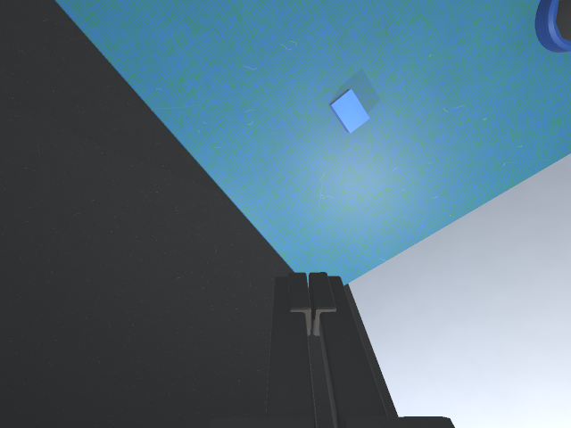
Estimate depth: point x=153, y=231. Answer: About 1154 millimeters.
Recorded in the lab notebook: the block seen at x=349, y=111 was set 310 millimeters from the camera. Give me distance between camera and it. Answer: 310 millimeters.
